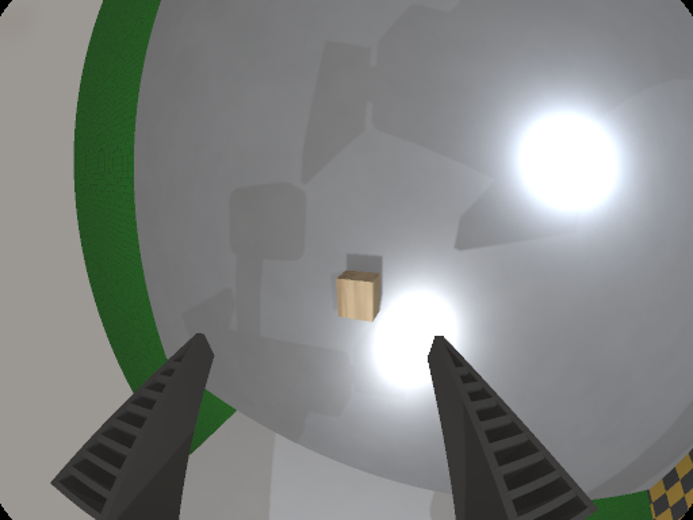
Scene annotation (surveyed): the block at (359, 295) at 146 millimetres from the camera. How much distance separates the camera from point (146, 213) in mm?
244 millimetres.
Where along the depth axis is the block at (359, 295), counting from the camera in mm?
146 millimetres.
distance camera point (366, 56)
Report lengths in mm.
117 millimetres.
